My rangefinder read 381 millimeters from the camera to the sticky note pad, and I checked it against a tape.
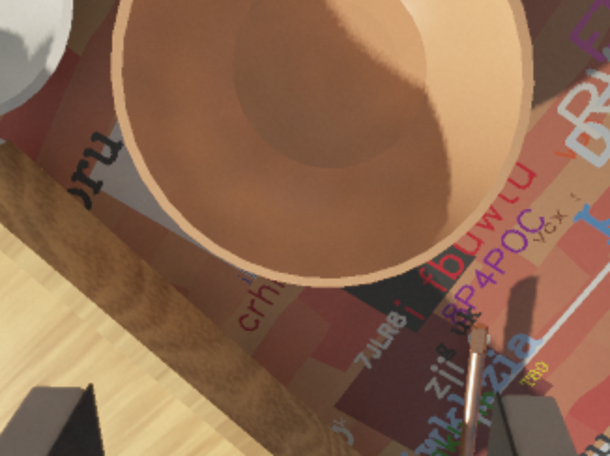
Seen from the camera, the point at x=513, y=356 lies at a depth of 287 millimeters.
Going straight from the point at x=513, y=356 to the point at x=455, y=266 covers 45 millimeters.
